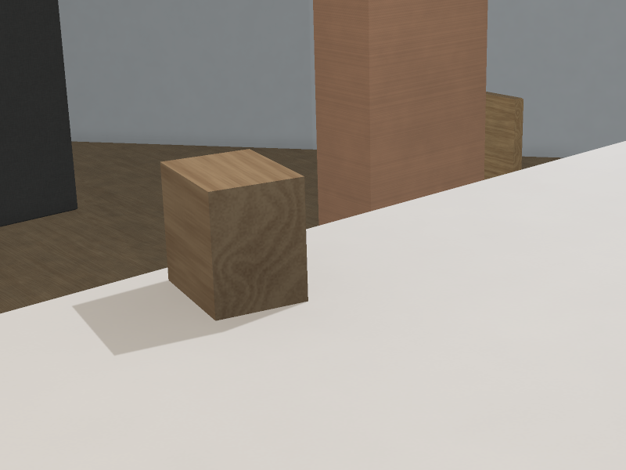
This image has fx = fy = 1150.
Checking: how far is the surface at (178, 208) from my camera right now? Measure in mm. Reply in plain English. 330 millimeters, roughly.
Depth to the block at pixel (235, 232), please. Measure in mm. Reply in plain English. About 312 millimeters from the camera.
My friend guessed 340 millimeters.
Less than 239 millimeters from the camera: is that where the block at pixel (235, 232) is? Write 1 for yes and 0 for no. 0
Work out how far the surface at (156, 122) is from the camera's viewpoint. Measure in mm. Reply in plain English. 3878 millimeters from the camera.
